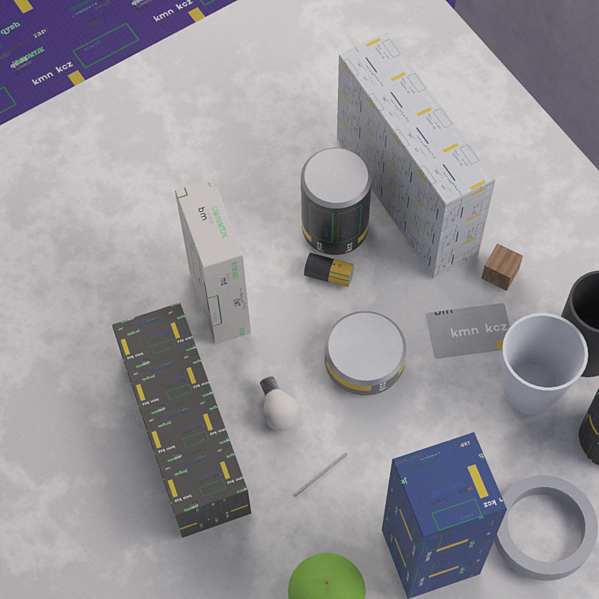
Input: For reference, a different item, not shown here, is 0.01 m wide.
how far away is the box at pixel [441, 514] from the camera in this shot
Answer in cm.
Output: About 112.2 cm from the camera.
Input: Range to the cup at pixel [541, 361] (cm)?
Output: Close to 139.8 cm.
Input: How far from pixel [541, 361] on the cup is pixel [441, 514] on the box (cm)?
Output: Around 32.7 cm.
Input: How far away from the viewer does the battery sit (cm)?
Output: 143.7 cm from the camera.
